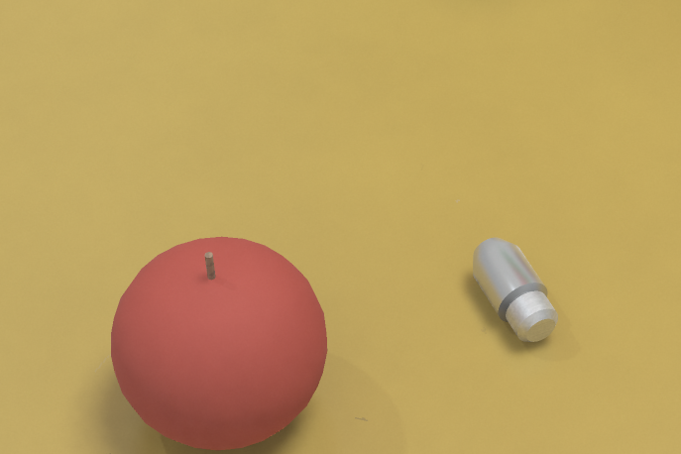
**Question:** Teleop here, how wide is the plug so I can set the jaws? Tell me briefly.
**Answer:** Around 1.9 cm across.

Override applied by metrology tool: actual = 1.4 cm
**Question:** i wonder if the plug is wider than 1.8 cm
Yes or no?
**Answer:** No

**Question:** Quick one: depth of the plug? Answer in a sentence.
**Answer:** That's 38.2 cm.

